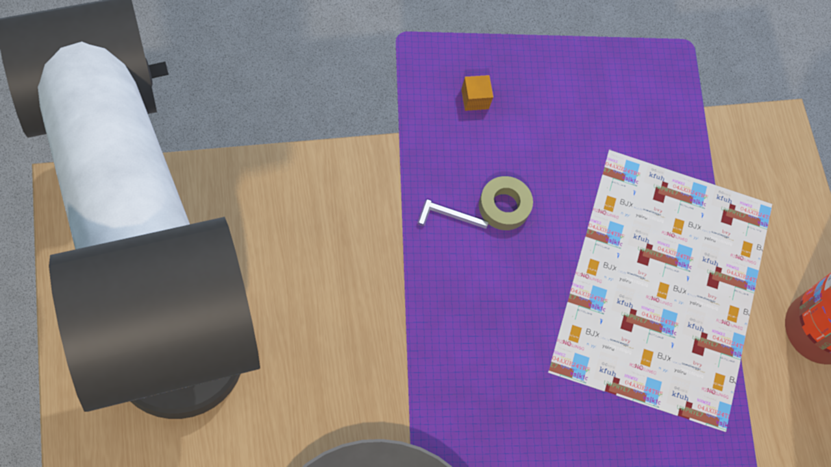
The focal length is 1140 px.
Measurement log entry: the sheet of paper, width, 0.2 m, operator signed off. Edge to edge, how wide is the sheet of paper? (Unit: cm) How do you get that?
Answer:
Actual span ≈ 20.0 cm (given)
No estimate is needed, so the answer is 20.0 cm.
